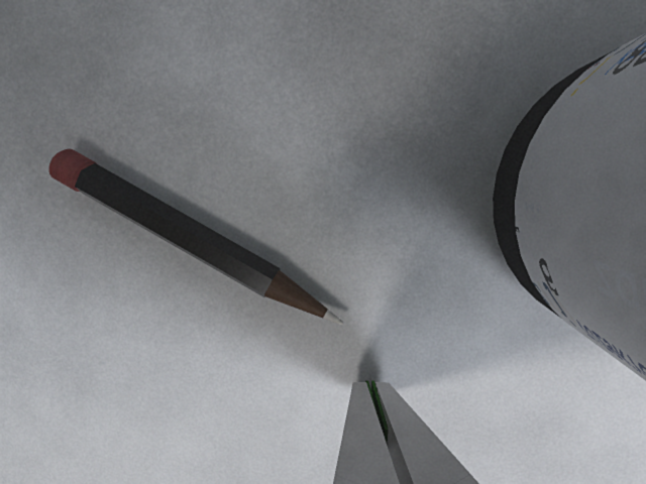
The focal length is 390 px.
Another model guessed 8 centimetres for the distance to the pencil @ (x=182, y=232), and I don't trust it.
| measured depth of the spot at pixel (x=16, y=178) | 10.9 centimetres |
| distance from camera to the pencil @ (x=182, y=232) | 9.7 centimetres |
